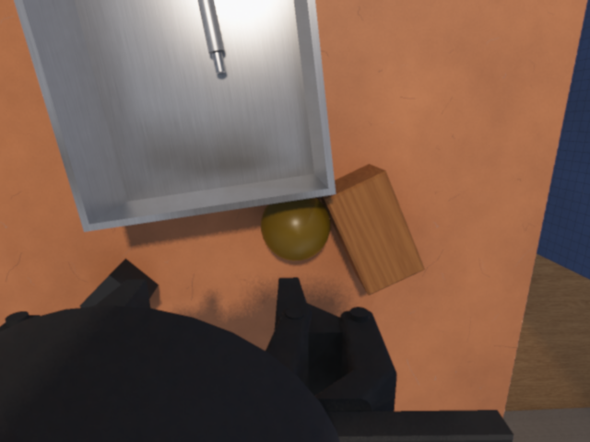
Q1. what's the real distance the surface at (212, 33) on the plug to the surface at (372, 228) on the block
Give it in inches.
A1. 5.2

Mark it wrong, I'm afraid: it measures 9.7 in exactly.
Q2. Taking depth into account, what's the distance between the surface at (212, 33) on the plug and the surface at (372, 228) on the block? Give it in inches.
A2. 9.7

